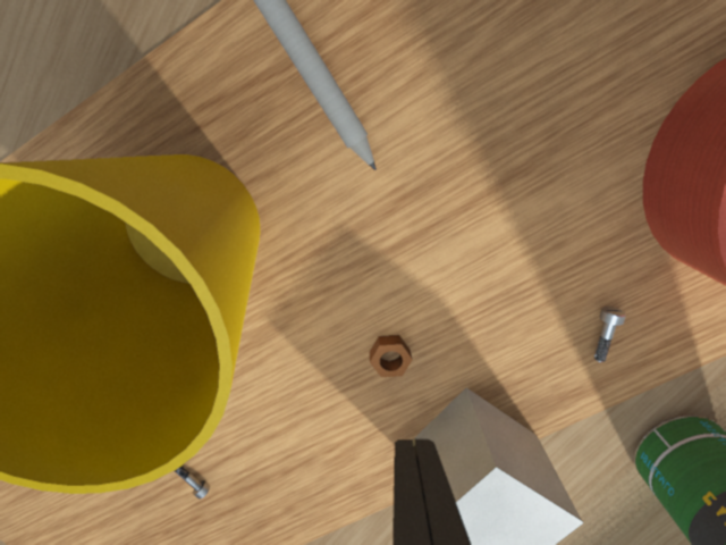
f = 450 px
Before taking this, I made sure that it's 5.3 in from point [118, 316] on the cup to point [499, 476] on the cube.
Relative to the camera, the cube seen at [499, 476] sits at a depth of 6 in.
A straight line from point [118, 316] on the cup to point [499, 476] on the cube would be 5.3 in long.
